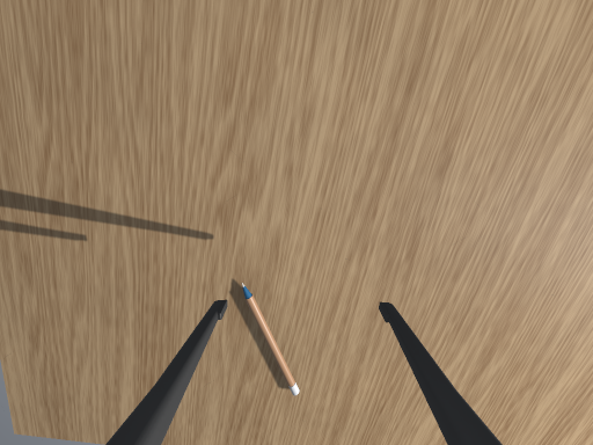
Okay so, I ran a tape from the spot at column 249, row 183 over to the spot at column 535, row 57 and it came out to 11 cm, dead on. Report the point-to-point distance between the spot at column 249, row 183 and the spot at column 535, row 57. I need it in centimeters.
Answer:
11 cm
